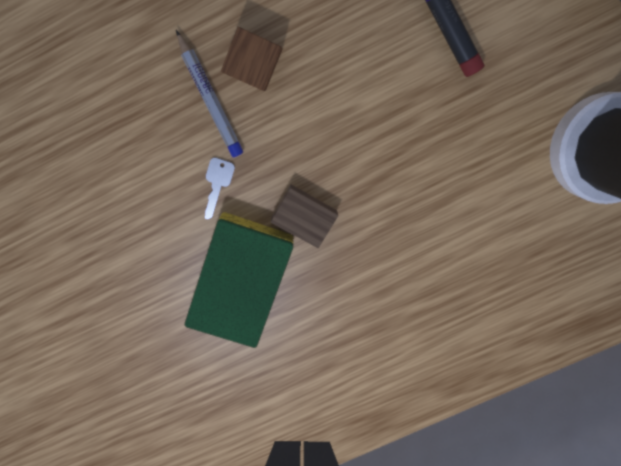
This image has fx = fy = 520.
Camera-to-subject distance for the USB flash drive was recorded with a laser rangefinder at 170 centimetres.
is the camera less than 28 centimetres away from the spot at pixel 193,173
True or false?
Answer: False.
